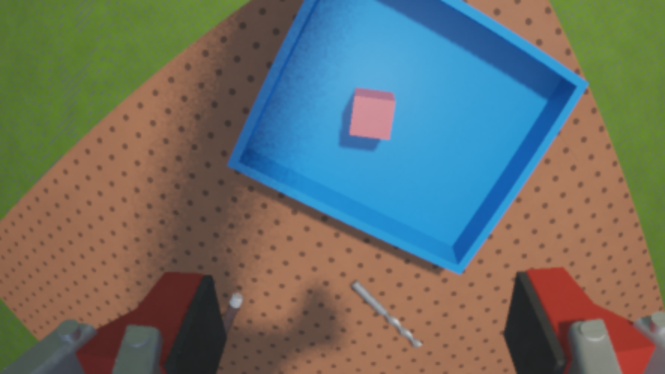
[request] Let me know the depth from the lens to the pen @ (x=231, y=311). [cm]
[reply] 33.8 centimetres
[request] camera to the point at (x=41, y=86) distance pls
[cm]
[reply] 107 centimetres
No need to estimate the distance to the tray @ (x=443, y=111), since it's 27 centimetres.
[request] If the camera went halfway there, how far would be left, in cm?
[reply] 13.5 centimetres
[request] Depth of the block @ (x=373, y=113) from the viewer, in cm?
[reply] 25.1 centimetres
